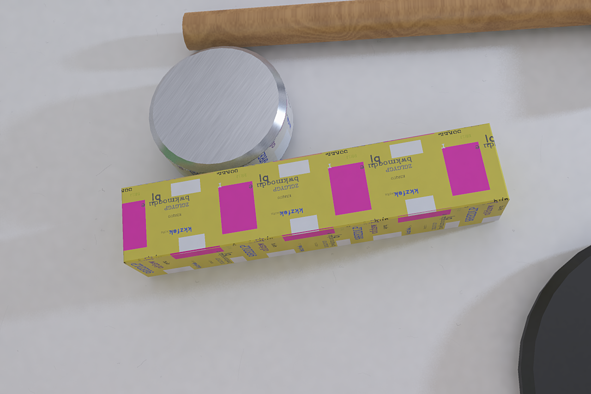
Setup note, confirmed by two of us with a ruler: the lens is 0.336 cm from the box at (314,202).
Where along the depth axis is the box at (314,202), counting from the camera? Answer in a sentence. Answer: I think there's been a mix-up: it looks like 0.336 m, not 0.336 cm.
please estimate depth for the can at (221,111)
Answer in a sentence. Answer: I'd estimate 0.366 m.
